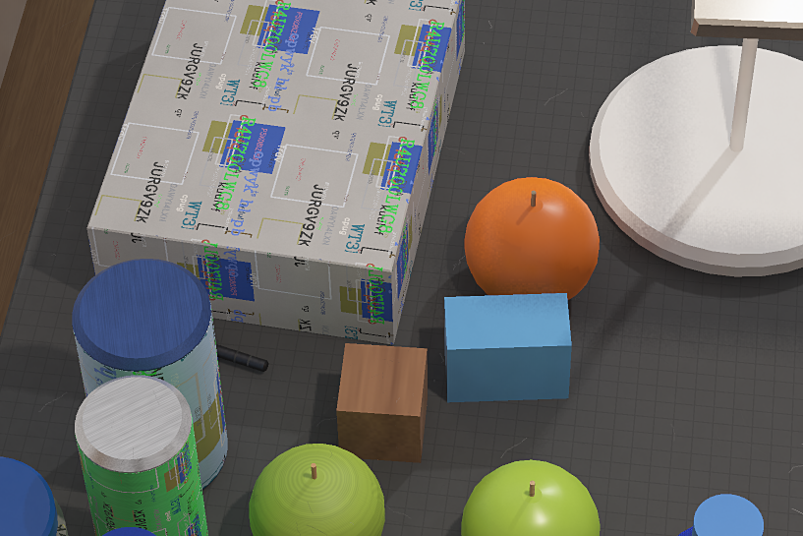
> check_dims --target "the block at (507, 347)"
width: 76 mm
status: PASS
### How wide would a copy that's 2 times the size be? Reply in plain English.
Going by the figure you gave, it's 152 mm.

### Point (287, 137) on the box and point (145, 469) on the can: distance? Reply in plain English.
319 mm

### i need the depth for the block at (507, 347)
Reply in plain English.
That's 1548 mm.

